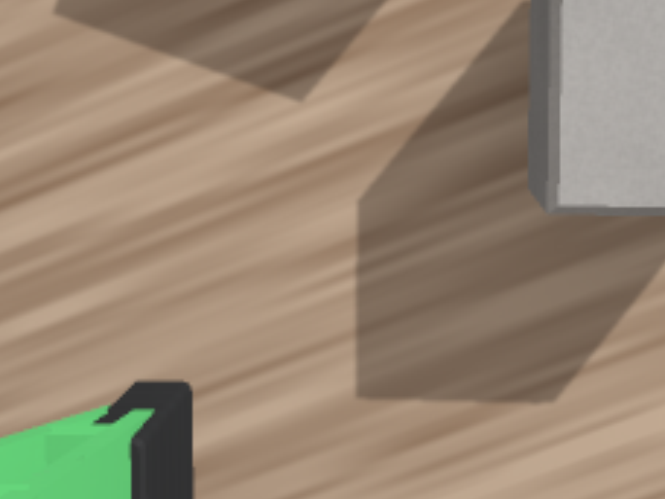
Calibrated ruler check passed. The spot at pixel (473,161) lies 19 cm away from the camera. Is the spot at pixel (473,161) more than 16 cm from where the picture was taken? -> yes
